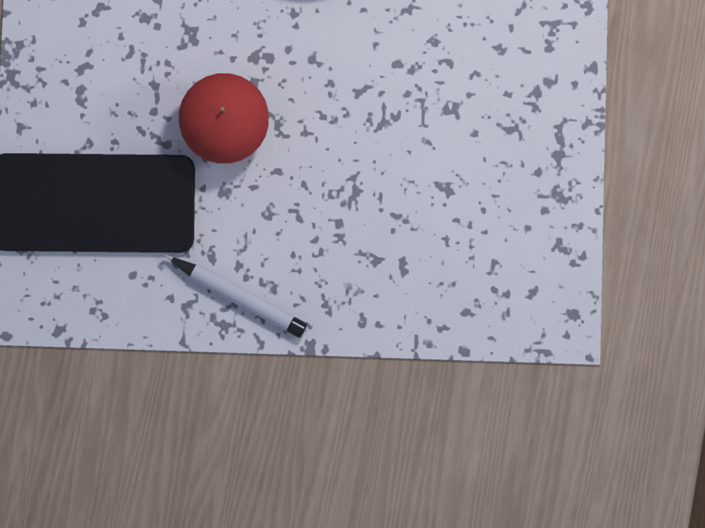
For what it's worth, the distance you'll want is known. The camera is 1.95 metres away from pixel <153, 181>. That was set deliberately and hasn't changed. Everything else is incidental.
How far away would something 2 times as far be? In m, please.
3.9 m
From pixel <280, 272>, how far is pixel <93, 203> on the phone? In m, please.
Roughly 0.12 m
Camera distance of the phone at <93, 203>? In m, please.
Roughly 1.95 m
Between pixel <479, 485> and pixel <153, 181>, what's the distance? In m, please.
Roughly 0.28 m
